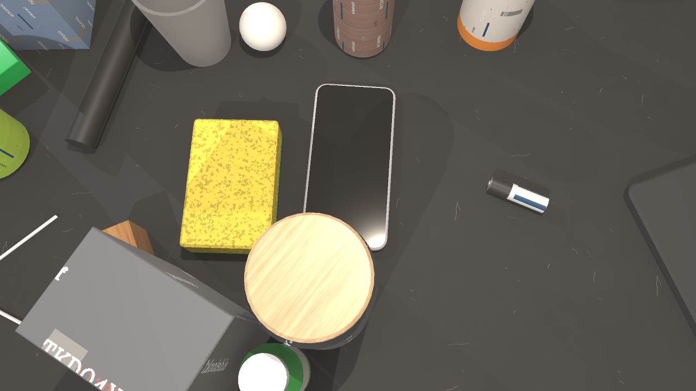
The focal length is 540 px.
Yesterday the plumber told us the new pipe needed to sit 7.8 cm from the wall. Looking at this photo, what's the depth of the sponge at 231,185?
About 44.2 cm
